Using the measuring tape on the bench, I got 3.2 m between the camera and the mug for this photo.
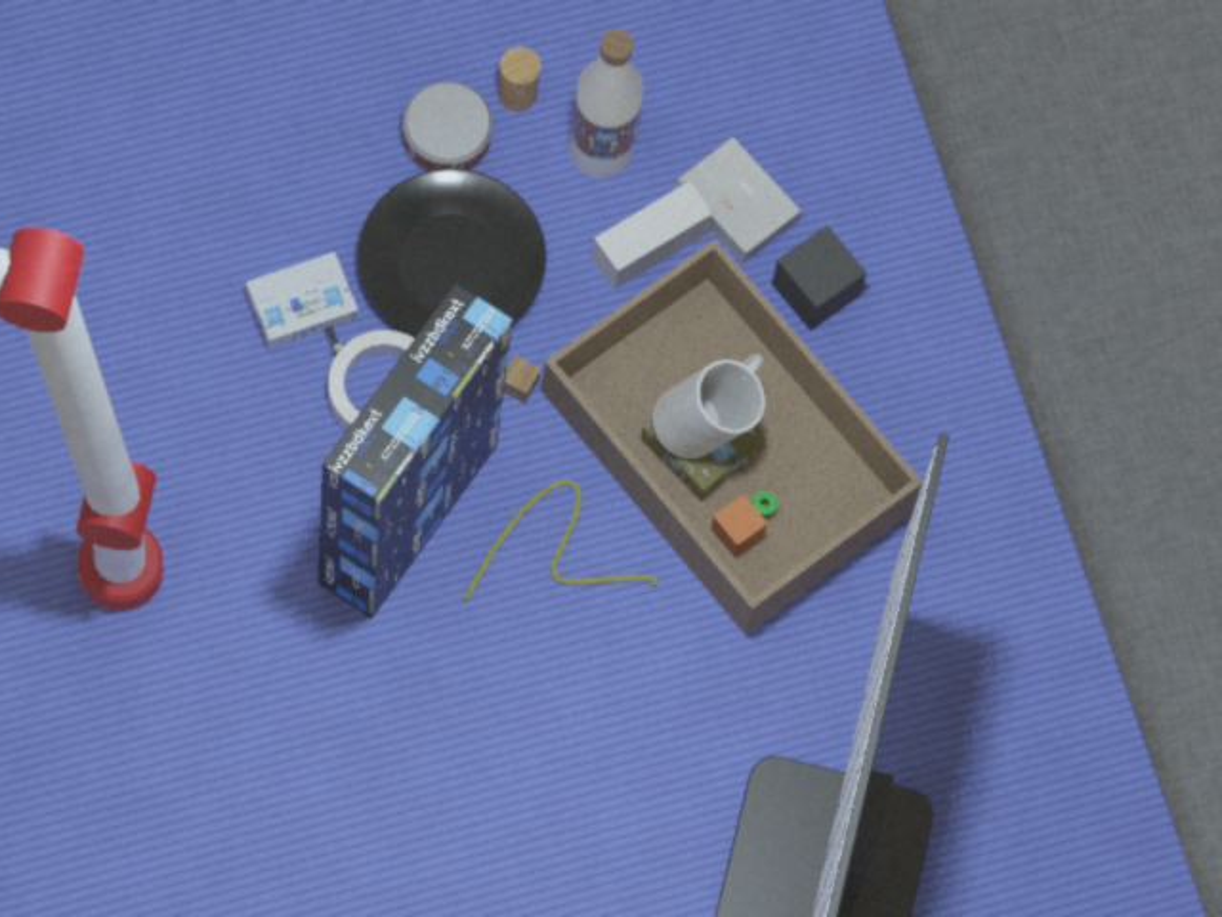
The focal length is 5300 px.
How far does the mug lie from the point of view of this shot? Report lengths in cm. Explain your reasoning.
Depth ≈ 320.0 cm (from the question)
Answer: 320.0 cm
